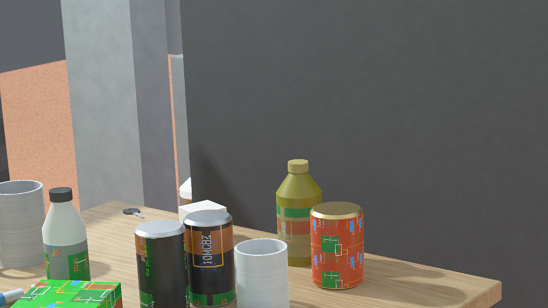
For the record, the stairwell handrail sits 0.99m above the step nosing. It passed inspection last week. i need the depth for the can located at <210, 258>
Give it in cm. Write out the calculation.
Physical size ≈ 6.2 cm
Edge pixels: (187, 260), (234, 257)
Size in pixels = √((234 − 187)² + (260 − 257)²) = 47 px
Focal length ≈ 1200 px
Distance = focal length × physical size ÷ size in pixels = 1200 × 6.2 ÷ 47 = 158.3 cm
